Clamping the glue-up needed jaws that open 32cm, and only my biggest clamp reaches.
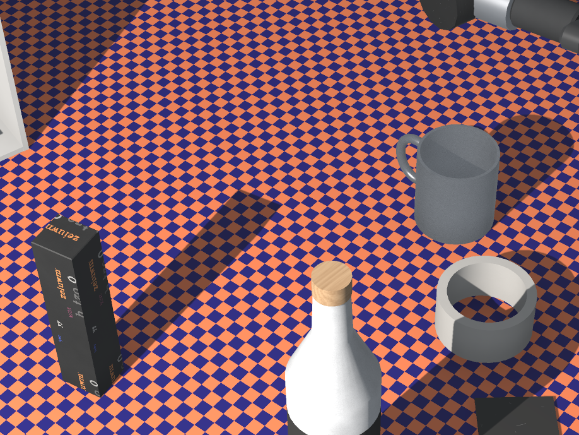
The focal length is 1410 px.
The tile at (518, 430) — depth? ~129.1cm.
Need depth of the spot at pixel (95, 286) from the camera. ~125.1cm.
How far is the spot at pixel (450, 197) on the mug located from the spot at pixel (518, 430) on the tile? ~25.2cm.
